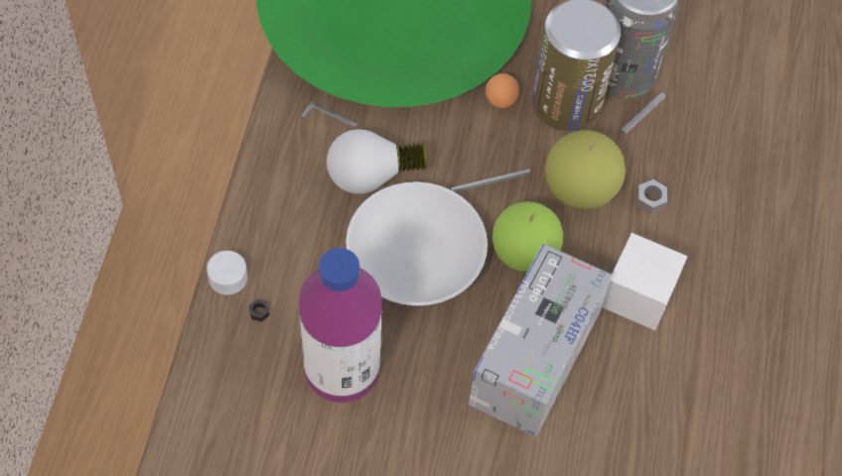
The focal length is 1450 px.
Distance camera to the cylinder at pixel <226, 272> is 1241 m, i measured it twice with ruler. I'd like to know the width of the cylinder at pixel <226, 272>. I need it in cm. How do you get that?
1241 m can't be right, so I'll go by the picture.
Distance from the camera ≈ 124.1 cm
Edges: (208, 272), (246, 272)
Span in the image = 246 - 208 = 38 px
Physical span = distance from the camera × span in the image / focal length = 124.1 × 38 / 1450 = 3.3 cm
